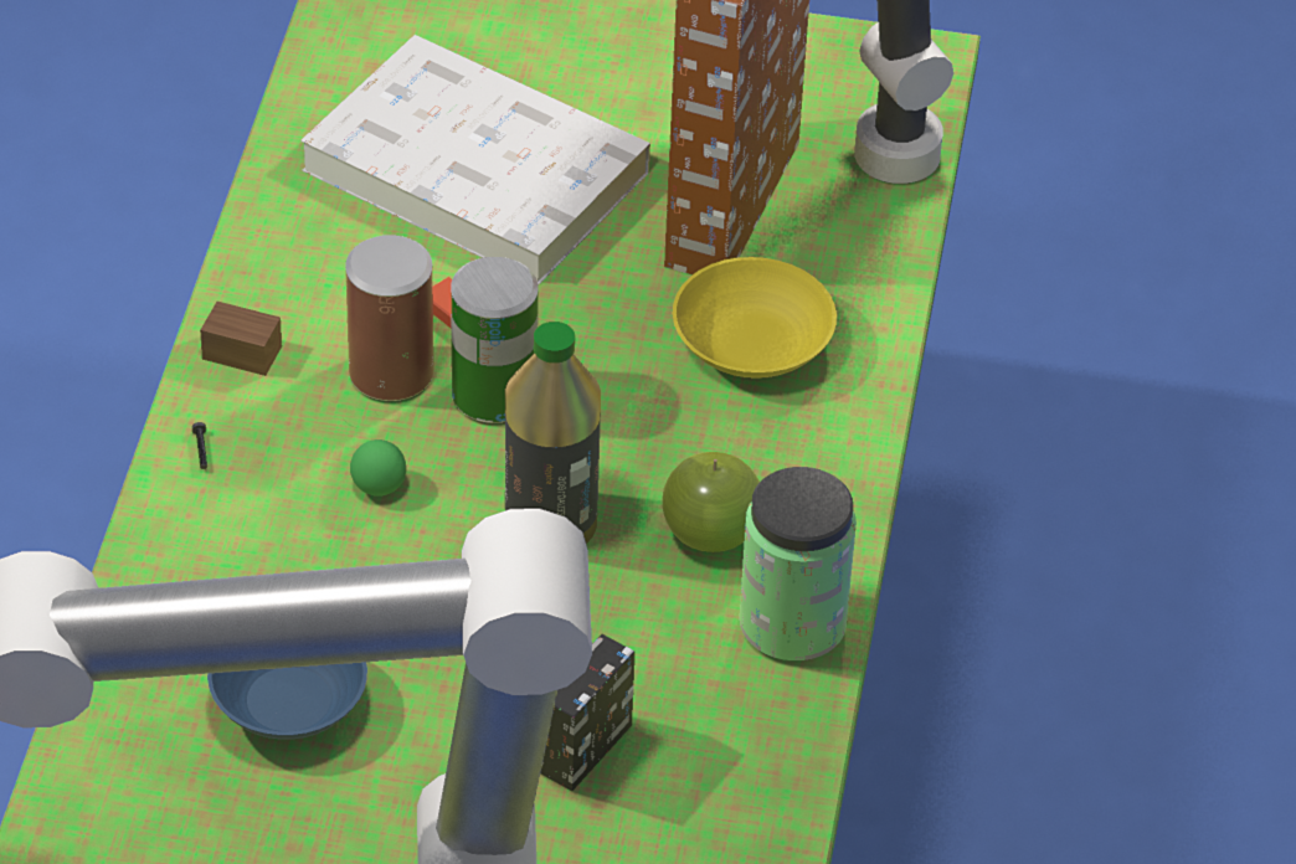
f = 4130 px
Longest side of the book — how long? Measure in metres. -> 0.24 m.
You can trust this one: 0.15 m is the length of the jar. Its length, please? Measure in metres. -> 0.15 m.
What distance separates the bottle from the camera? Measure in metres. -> 3.06 m.
